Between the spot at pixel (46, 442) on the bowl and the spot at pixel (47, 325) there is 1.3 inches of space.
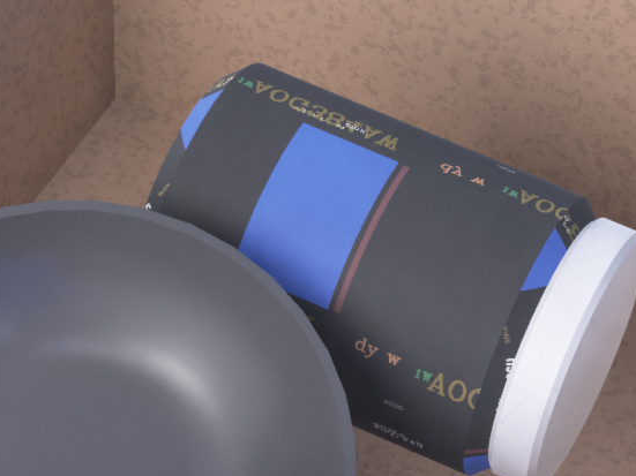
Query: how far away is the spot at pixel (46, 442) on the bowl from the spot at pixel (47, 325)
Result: 1.3 inches.
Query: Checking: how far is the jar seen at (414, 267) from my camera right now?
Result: 41 inches.
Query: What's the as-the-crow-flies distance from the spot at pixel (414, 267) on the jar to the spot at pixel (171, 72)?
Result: 9.7 inches.
